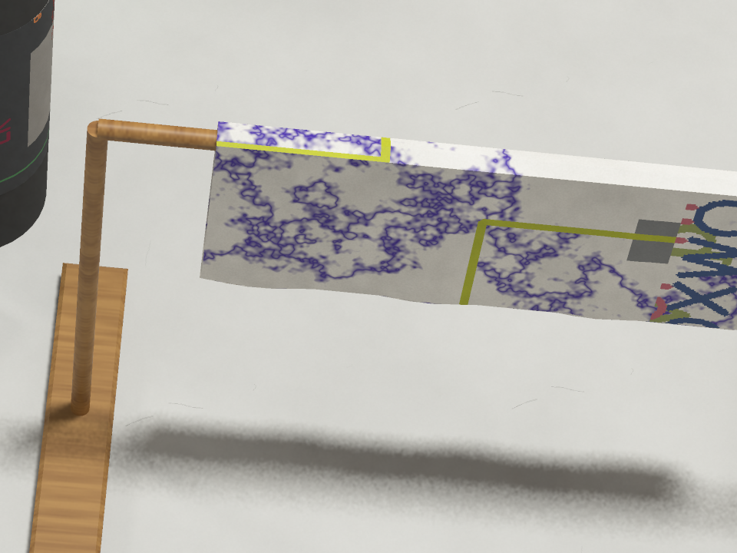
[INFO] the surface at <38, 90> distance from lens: 48.7 in.
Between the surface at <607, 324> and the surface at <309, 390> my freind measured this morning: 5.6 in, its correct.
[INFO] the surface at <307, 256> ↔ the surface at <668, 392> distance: 9.1 in.
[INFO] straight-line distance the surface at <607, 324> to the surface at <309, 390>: 5.6 in.
